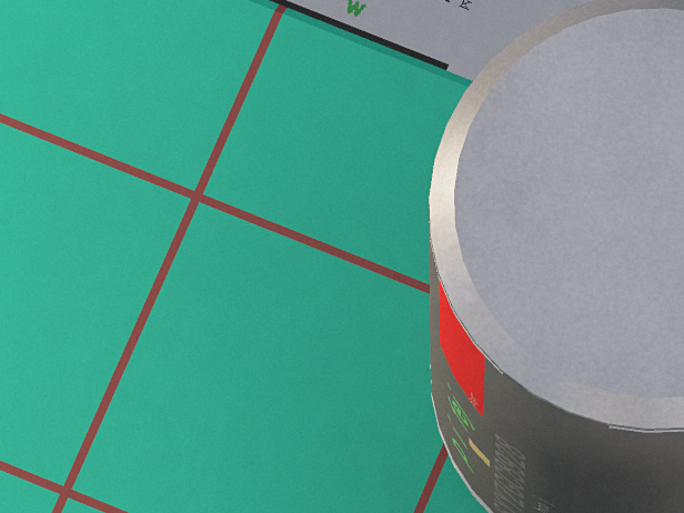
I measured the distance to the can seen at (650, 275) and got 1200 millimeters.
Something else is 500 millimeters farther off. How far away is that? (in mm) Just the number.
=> 1700
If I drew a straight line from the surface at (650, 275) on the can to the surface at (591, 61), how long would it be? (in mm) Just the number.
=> 41
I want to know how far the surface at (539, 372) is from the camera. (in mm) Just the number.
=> 1197
